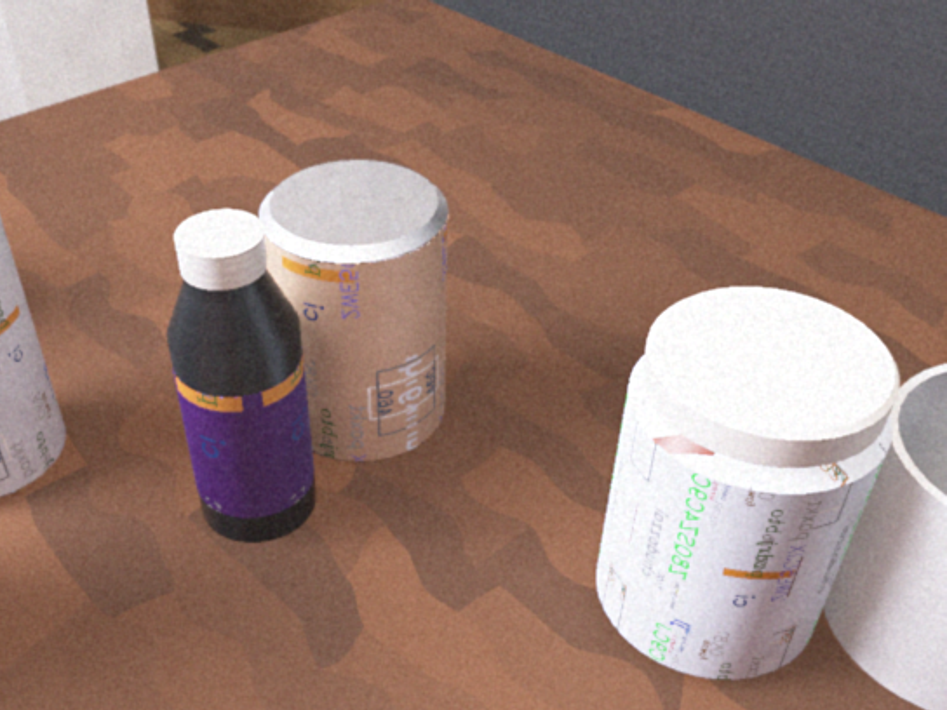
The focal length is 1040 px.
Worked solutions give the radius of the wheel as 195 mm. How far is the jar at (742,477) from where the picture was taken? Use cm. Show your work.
Actual span ≈ 7.5 cm
Edges: (623, 434), (853, 528)
Apparent span = √((853 − 623)² + (528 − 434)²) = 248 px
Distance from the camera = focal length × actual span / apparent span = 1040 × 7.5 / 248 = 31.5 cm
